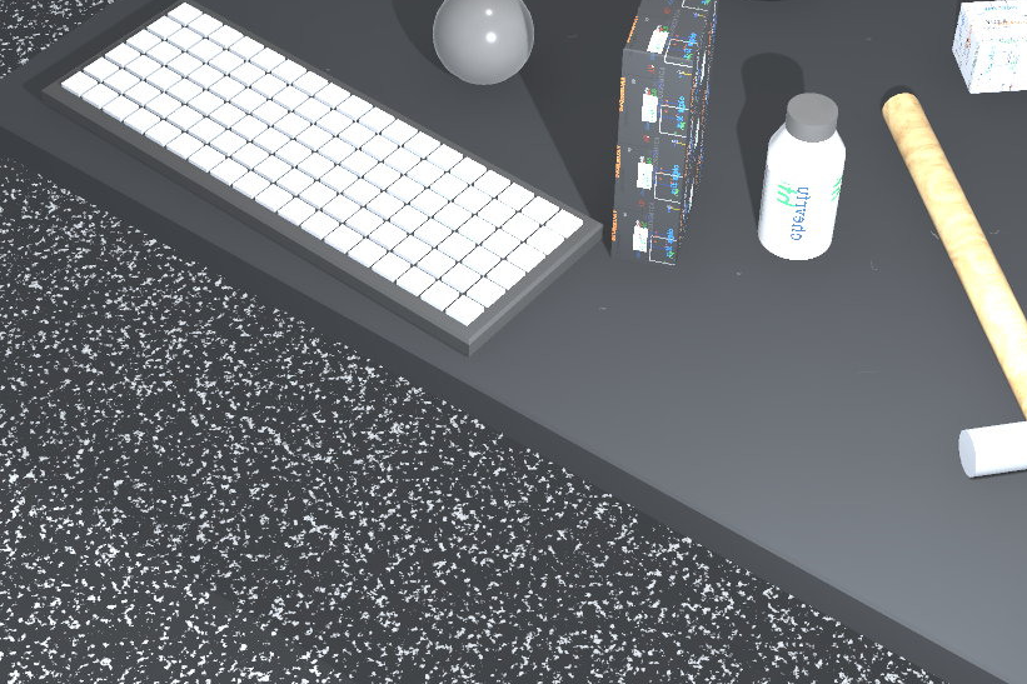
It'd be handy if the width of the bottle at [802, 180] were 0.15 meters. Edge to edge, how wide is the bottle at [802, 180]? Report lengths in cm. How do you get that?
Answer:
Distance ≈ 124.4 cm
Edges: (766, 171), (841, 181)
Span in the image = √((841 − 766)² + (181 − 171)²) = 76 px
Focal length ≈ 2080 px
Actual span = distance × span in the image ÷ focal length = 124.4 × 76 ÷ 2080 = 4.5 cm
